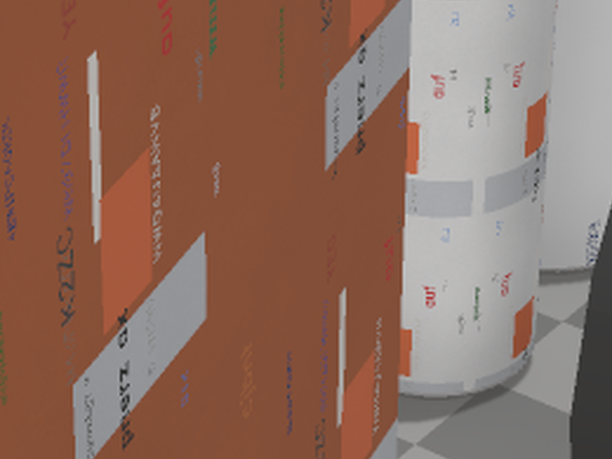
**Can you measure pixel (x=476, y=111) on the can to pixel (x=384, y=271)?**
It's about 4.8 inches.

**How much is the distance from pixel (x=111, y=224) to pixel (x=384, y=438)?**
Somewhere around 6.6 inches.

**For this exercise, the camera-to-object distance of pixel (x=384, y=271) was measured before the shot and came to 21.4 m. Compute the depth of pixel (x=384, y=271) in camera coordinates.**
21.4 m can't be right. It looks like about 21.4 inches.

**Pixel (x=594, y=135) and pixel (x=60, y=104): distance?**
Around 14.1 inches, point to point.

